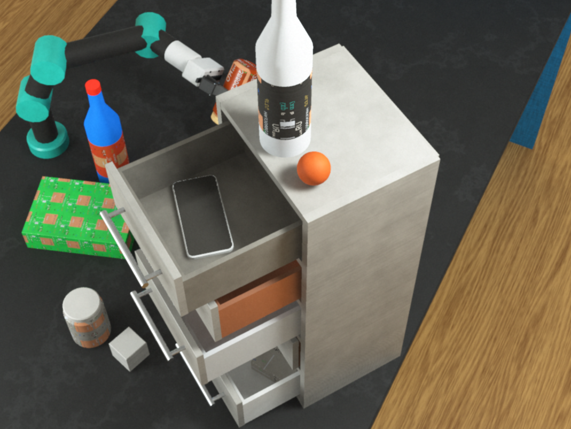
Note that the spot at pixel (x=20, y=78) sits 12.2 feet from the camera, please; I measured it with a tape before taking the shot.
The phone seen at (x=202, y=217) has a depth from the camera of 5.5 feet.
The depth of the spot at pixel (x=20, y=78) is 12.2 feet.
